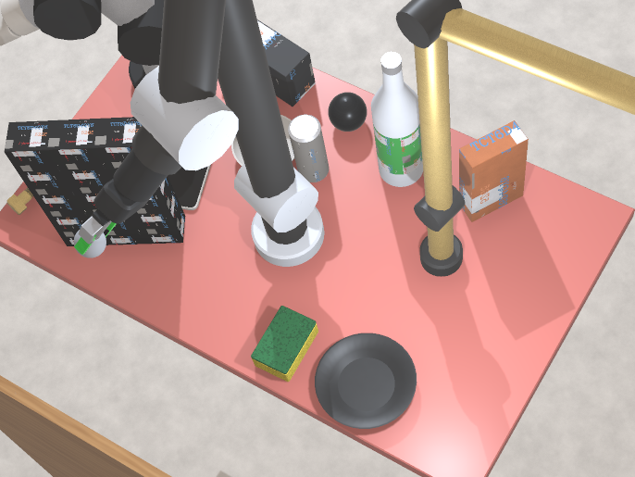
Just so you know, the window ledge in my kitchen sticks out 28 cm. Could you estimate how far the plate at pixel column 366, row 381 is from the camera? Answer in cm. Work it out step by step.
True size ≈ 15.6 cm
Opposite edges: (315, 380), (416, 380)
Size in pixels = 416 - 315 = 101 px
Focal length ≈ 1170 px
Depth = focal length × true size / size in pixels = 1170 × 15.6 / 101 = 180.7 cm
